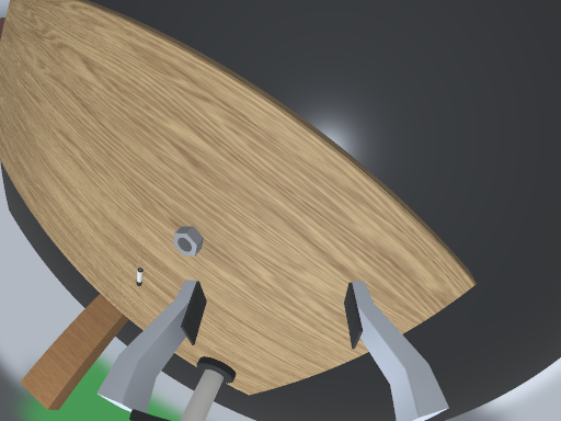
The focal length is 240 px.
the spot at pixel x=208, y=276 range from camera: 12.3 inches
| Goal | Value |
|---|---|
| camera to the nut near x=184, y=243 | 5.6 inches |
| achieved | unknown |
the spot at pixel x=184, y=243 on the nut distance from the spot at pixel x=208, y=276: 2.3 inches
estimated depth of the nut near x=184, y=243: 11.2 inches
